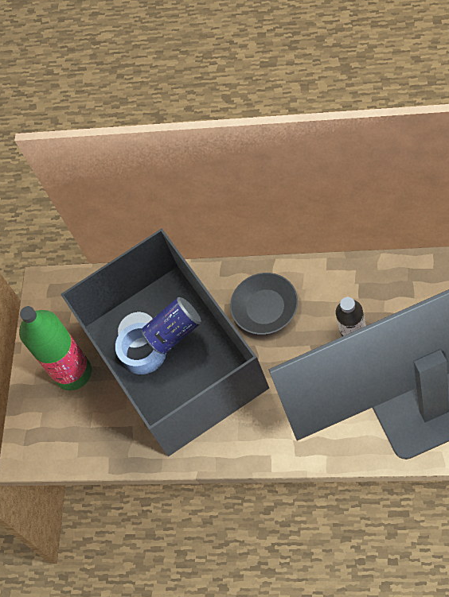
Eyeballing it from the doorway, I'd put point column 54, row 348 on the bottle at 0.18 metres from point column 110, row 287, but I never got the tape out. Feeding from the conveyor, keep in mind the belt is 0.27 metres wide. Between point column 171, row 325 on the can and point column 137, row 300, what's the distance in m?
0.22 metres
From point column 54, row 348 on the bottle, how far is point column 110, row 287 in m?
0.24 metres
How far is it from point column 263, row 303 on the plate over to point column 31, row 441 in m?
0.59 metres
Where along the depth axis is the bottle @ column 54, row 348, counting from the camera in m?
2.48 metres
